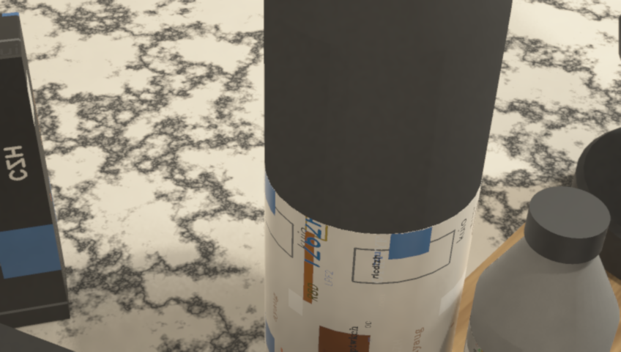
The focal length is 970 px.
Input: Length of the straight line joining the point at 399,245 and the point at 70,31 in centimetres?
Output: about 48.6 centimetres
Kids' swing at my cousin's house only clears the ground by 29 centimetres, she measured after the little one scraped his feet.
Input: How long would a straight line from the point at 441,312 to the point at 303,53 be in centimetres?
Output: about 13.6 centimetres
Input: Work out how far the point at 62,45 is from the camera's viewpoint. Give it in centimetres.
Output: about 75.1 centimetres
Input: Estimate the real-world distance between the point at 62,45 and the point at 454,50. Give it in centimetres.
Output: about 50.2 centimetres
